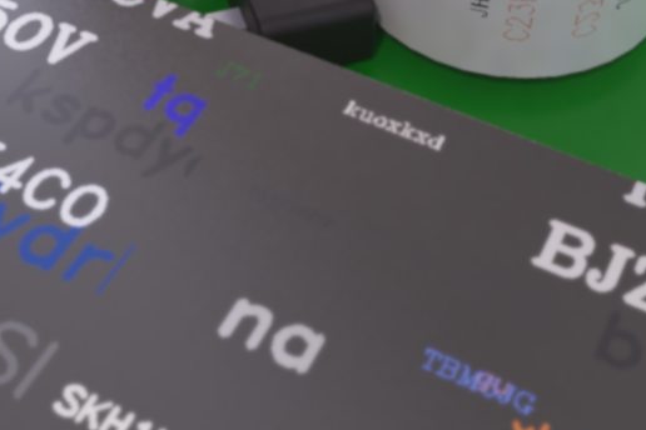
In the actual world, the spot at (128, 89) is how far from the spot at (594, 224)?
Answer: Between the spot at (128, 89) and the spot at (594, 224), the distance is 5.1 centimetres.
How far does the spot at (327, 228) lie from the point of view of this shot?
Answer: The depth of the spot at (327, 228) is 10.7 centimetres.
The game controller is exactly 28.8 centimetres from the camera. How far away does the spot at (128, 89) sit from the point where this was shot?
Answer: The distance from the camera to the spot at (128, 89) is 11.7 centimetres.
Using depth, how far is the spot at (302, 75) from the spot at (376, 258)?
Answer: The segment joining the spot at (302, 75) and the spot at (376, 258) has a length of 2.5 centimetres.
